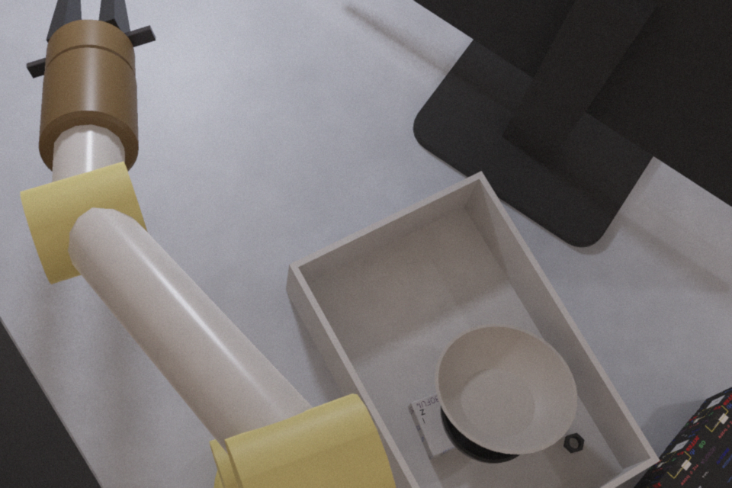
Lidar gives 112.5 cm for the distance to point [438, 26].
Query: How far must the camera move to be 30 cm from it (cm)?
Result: 82.5 cm
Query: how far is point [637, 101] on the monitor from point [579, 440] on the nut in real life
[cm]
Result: 31.1 cm
